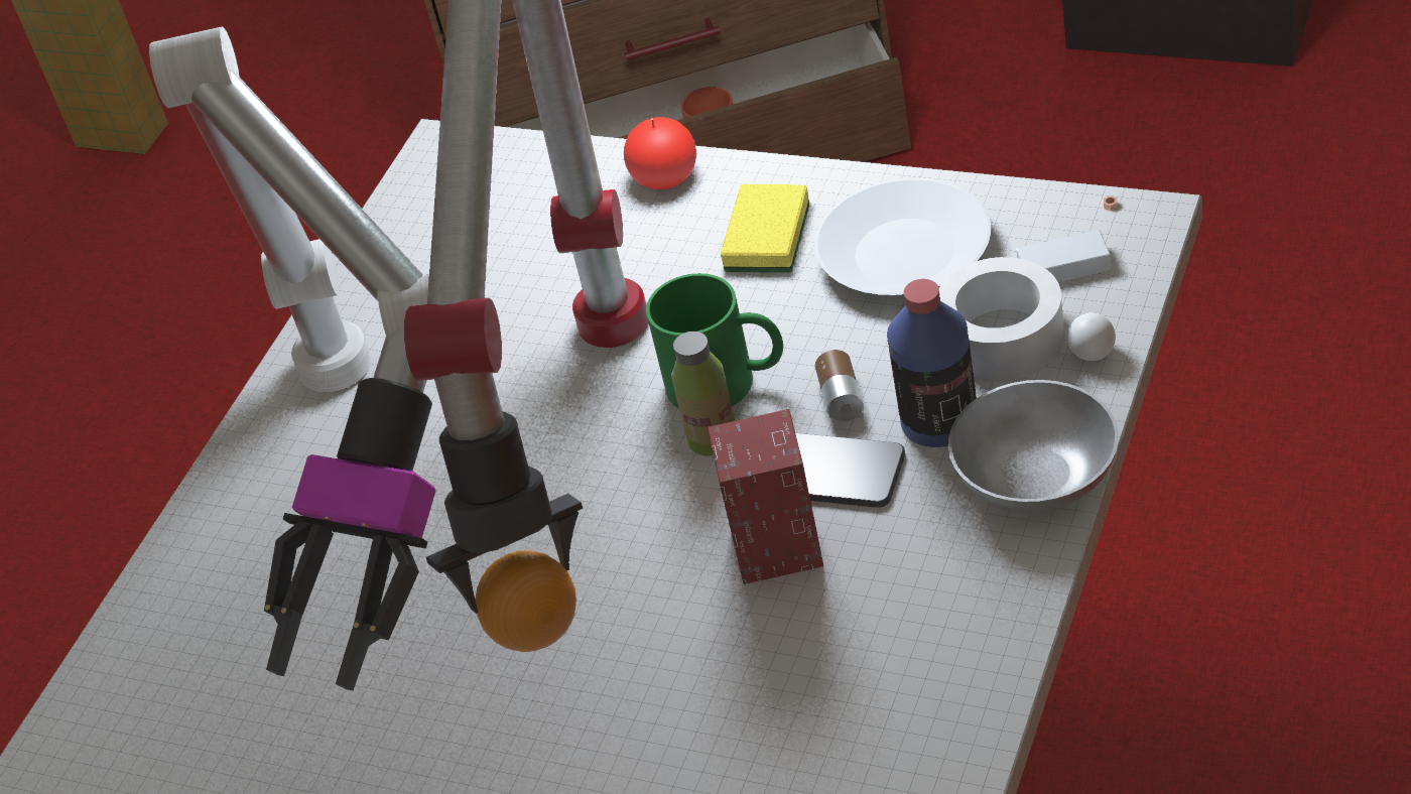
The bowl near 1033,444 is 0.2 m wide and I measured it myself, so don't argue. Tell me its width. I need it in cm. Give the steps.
True span = 20.0 cm (your figure)
Answer: 20.0 cm
